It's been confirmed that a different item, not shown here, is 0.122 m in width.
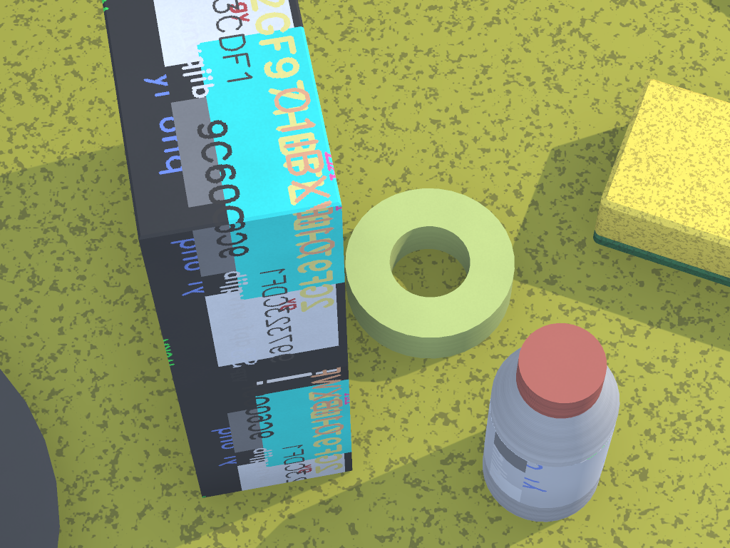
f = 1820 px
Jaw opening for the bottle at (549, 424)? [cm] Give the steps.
Depth ≈ 63.8 cm
Endpoints: (489, 410), (612, 434)
Size in pixels = √((612 - 489)² + (434 - 410)²) = 125 px
Physical size = depth × size in pixels / focal length = 63.8 × 125 / 1820 = 4.4 cm
